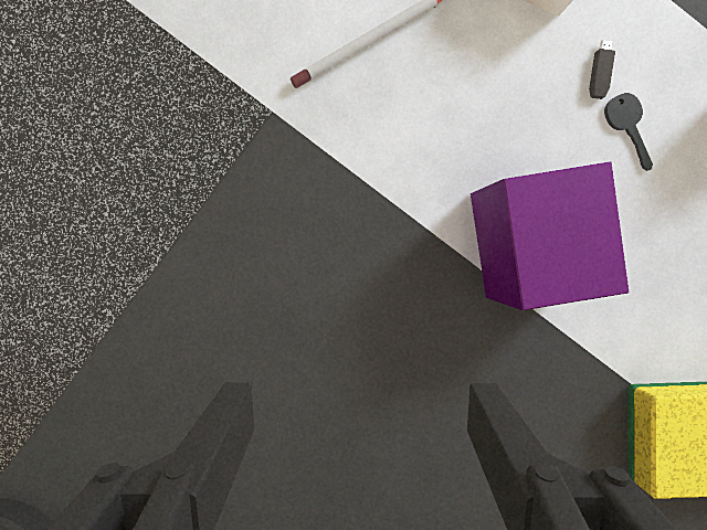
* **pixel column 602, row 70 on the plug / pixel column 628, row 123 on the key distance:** 41 millimeters
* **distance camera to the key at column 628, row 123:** 294 millimeters
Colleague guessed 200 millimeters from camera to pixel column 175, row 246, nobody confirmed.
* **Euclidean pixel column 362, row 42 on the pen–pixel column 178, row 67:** 799 millimeters
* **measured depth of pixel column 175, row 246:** 297 millimeters
